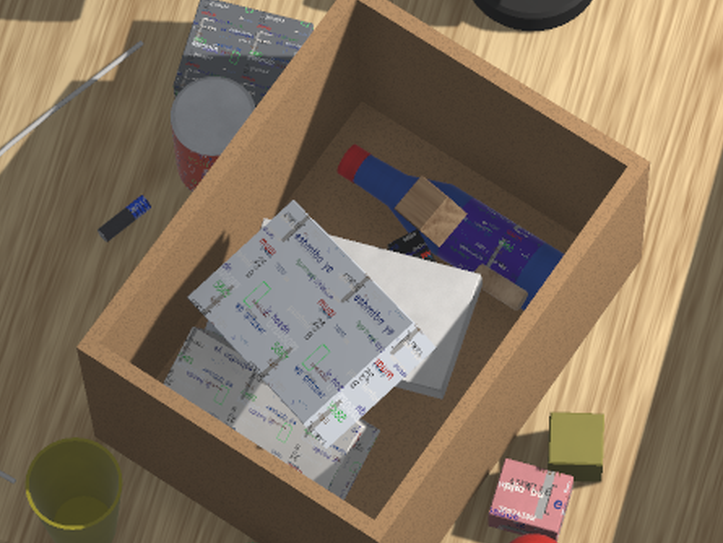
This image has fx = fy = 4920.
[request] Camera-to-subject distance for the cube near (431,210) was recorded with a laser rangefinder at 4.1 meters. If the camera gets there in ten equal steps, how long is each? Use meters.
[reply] 0.41
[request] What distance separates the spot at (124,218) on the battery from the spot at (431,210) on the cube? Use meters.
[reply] 0.32
